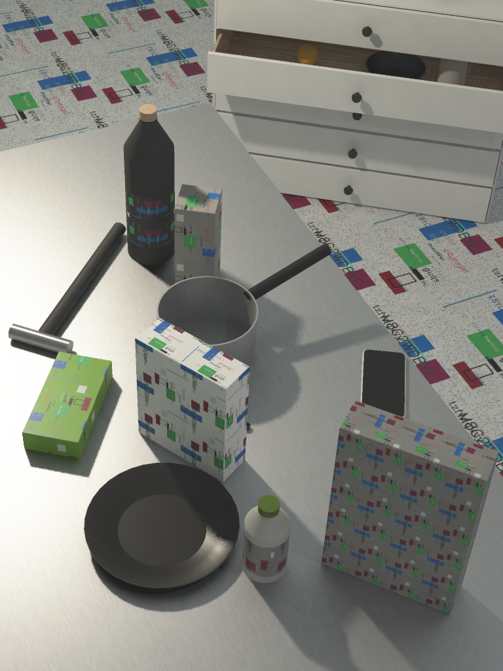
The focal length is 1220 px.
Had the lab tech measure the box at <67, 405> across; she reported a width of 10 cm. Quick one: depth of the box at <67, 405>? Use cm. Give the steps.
Real size = 10.0 cm (given)
Edge pixels: (39, 393), (96, 415)
Apparent size = √((96 − 39)² + (415 − 393)²) = 61 px
Distance from the camera = focal length × real size / apparent size = 1220 × 10.0 / 61 = 200.0 cm
